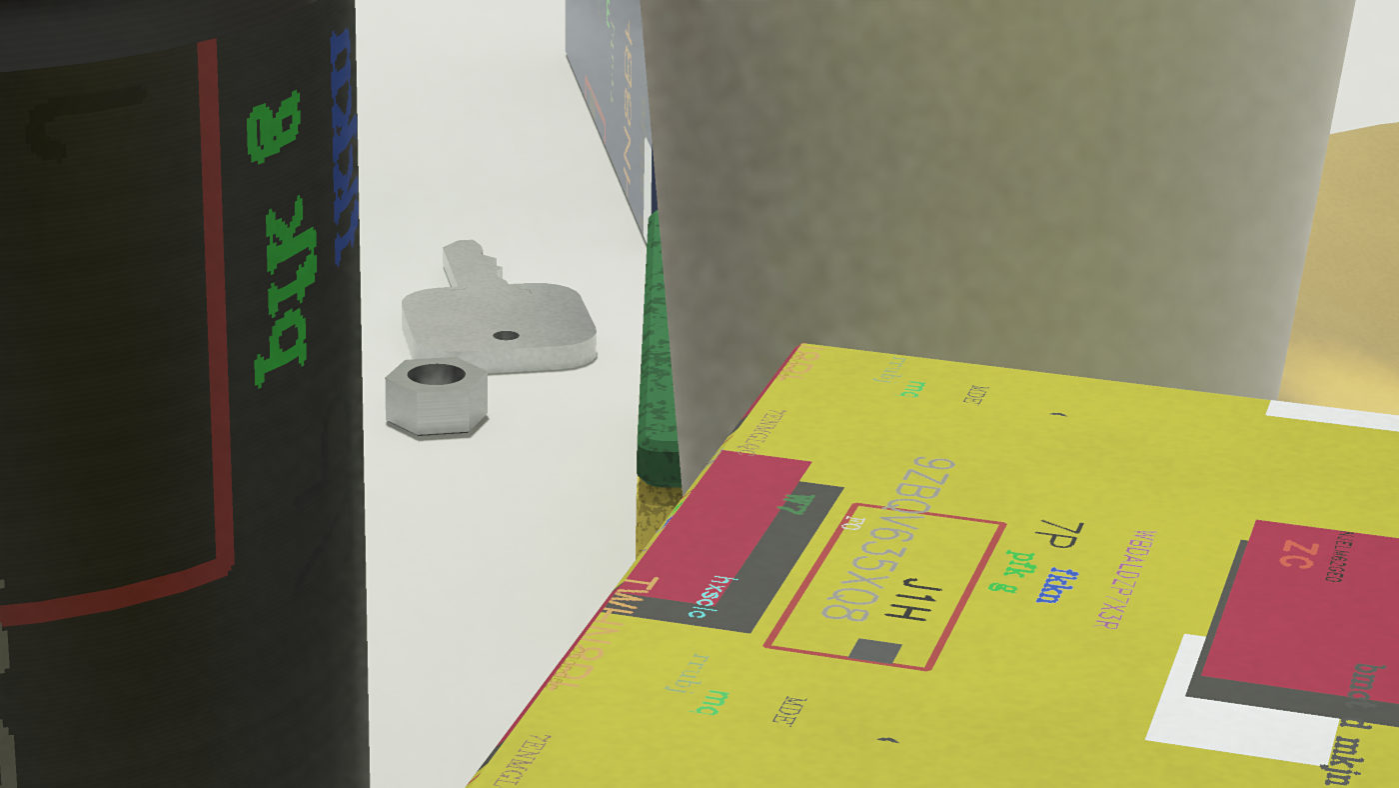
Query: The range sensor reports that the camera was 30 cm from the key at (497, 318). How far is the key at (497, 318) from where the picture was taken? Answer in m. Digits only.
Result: 0.3
